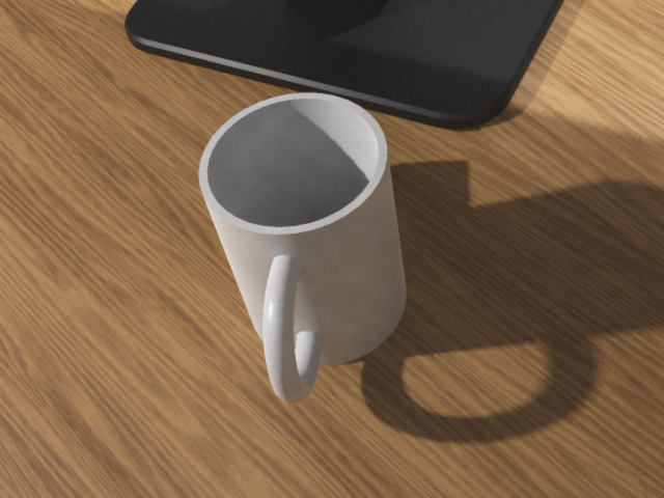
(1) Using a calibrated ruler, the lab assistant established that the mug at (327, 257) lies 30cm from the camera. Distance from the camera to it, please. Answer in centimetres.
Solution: 30cm.
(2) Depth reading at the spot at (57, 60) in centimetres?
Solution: Roughly 49.3cm.
